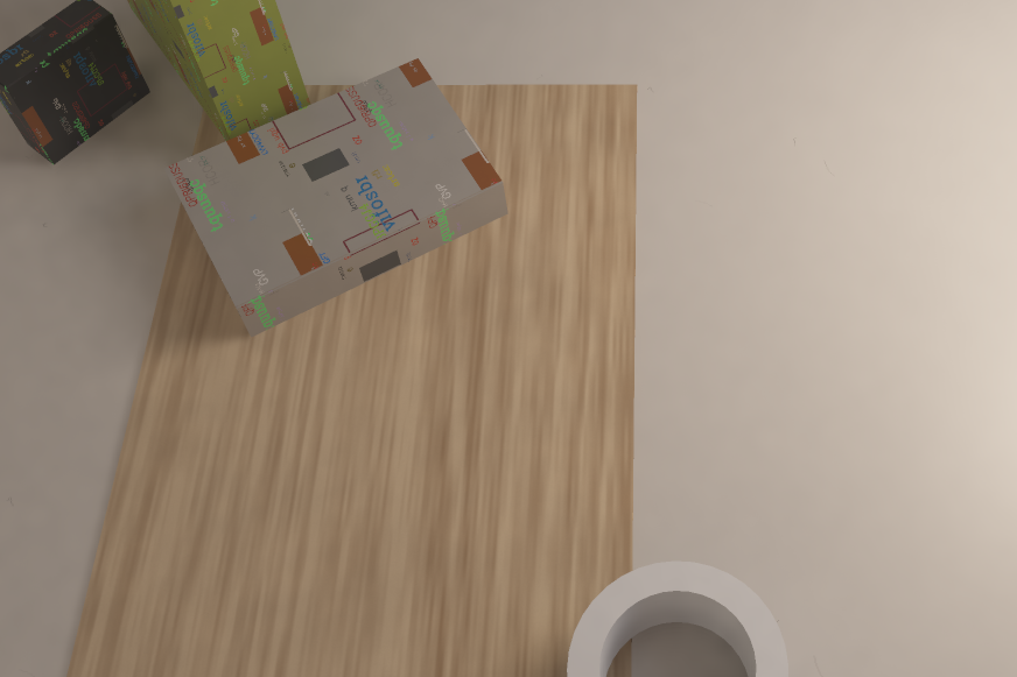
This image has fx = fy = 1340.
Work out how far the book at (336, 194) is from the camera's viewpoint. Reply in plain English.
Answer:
The depth of the book at (336, 194) is 82 cm.
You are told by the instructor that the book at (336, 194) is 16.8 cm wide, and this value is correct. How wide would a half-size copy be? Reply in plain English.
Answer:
Going by the figure you gave, it's 8.4 cm.
